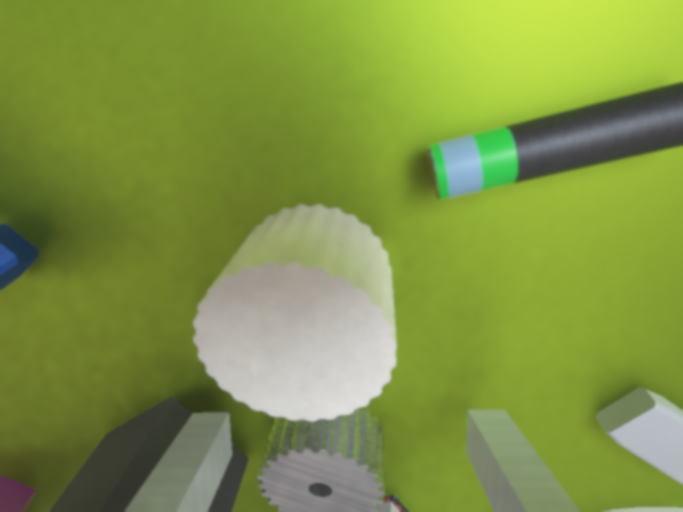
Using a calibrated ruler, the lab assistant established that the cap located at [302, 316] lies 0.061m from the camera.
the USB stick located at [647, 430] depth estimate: 0.093m
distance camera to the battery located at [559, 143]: 0.06m
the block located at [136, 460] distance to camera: 0.095m
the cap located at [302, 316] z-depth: 0.061m
